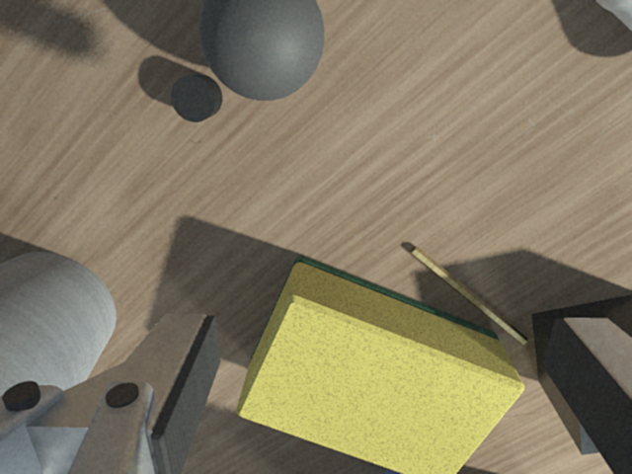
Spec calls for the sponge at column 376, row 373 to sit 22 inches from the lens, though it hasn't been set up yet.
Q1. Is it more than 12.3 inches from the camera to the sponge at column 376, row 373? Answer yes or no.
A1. No.

